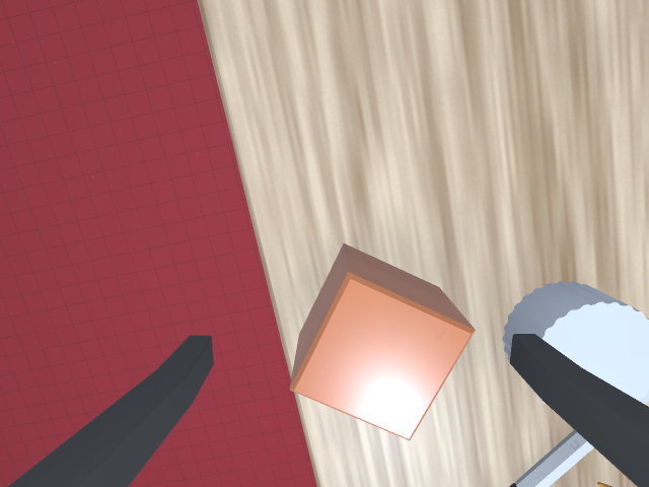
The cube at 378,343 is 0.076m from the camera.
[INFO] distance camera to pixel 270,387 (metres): 0.695
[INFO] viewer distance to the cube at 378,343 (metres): 0.076
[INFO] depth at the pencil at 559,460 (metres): 0.107
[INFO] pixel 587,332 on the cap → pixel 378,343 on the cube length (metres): 0.05
